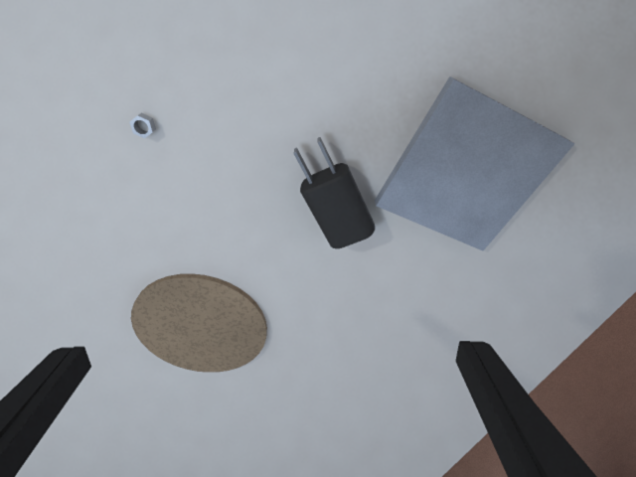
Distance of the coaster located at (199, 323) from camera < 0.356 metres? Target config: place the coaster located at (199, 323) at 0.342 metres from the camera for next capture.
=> yes
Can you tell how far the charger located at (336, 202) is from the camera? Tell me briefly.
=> 0.192 metres or so.
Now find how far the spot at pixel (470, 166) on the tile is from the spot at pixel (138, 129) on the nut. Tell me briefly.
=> 0.165 metres or so.
